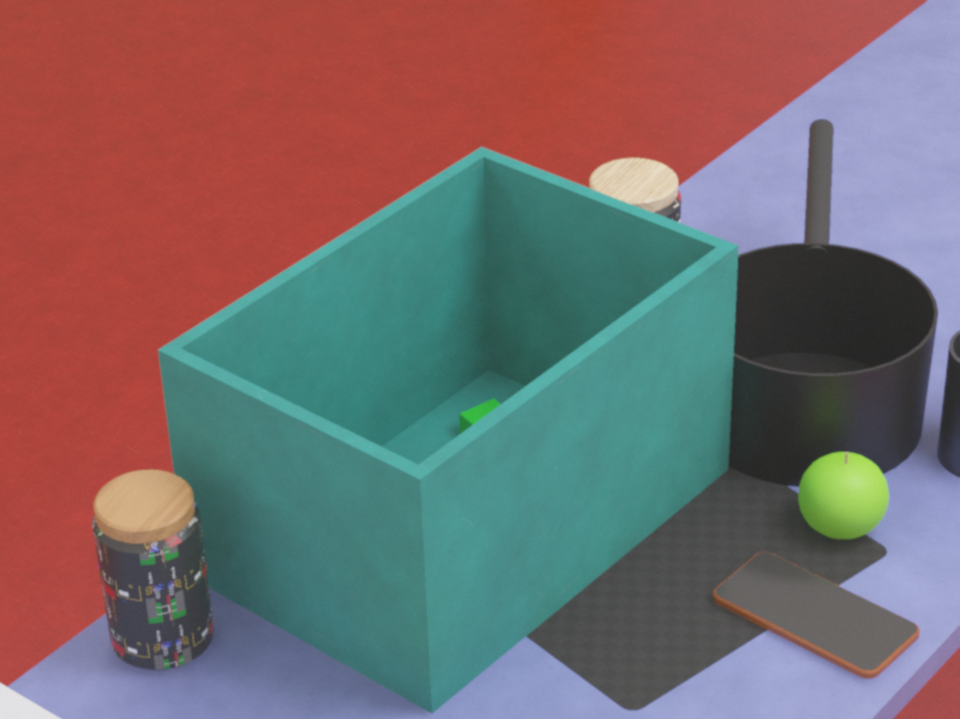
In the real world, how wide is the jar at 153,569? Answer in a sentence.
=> I'd say 0.08 m.
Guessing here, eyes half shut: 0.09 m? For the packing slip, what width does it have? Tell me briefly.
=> Somewhere near 0.08 m.
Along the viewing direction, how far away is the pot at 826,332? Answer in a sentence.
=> I'd estimate 2.11 m.
